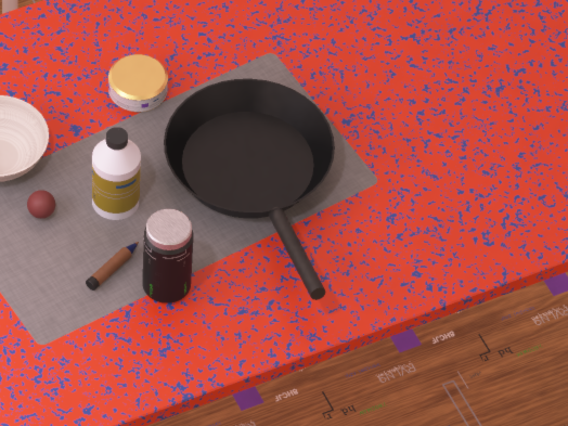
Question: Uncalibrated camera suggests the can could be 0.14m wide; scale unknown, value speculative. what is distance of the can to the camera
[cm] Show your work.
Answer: Real span ≈ 8.3 cm
Endpoints: (108, 82), (167, 82)
Apparent span = 167 - 108 = 59 px
Focal length ≈ 3250 px
Depth = focal length × real span / apparent span = 3250 × 8.3 / 59 = 457.2 cm
